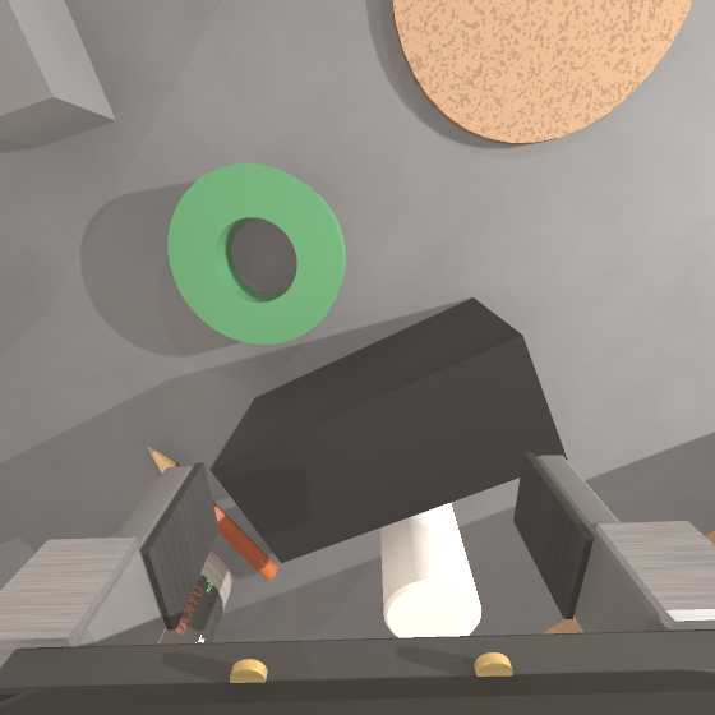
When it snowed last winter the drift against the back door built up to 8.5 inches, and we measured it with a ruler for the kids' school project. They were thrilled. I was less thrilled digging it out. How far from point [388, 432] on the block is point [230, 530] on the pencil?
5.3 inches
